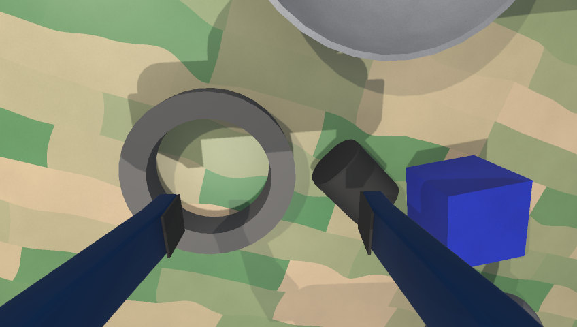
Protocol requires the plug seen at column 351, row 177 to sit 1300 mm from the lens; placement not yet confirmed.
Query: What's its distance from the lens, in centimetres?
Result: It's roughly 19.8 cm from the lens.
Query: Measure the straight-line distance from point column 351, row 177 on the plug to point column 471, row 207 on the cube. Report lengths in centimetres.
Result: Around 7.5 cm.
